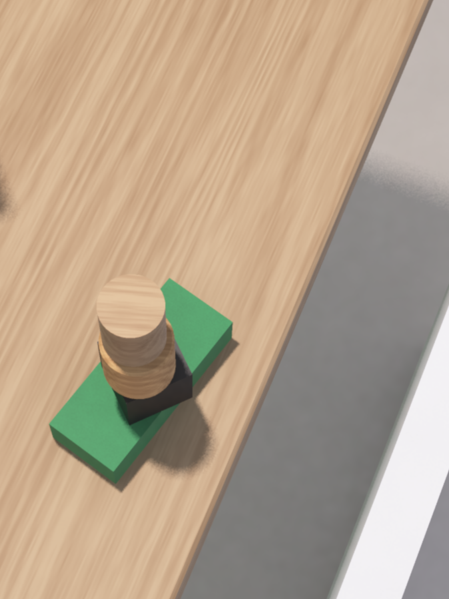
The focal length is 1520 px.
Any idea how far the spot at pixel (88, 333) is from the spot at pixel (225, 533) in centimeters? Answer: 75.8
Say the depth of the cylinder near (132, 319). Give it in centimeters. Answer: 58.2
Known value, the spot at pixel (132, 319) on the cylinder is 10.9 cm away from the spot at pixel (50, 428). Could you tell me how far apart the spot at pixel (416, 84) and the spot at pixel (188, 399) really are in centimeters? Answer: 98.9
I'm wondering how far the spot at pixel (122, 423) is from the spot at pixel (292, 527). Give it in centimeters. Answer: 79.3
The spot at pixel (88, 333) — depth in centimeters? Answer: 70.3
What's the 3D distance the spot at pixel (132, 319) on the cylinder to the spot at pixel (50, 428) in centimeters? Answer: 10.9
